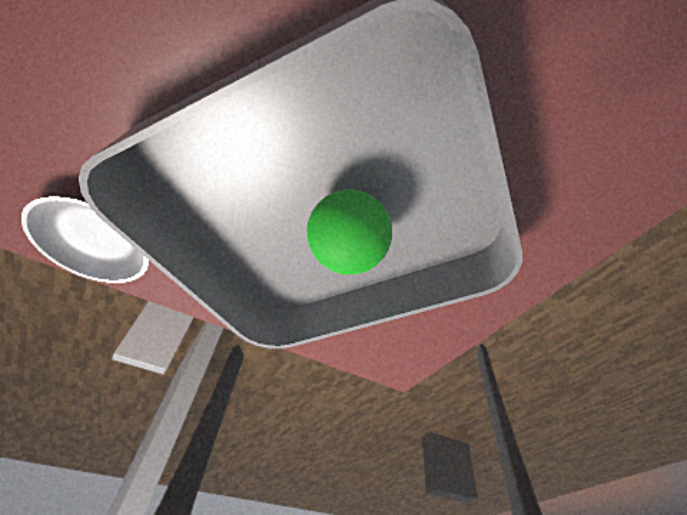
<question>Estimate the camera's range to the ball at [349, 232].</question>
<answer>21 cm</answer>
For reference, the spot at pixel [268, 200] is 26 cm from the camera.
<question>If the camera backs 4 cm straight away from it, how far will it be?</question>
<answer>30 cm</answer>
